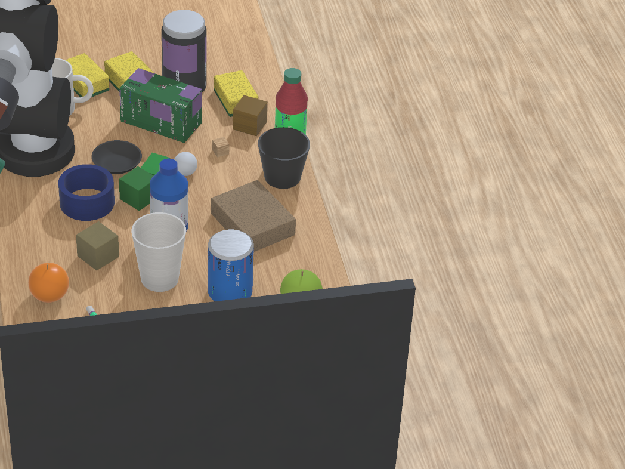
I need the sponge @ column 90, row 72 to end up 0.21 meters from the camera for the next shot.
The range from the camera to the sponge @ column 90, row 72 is 3.32 meters.
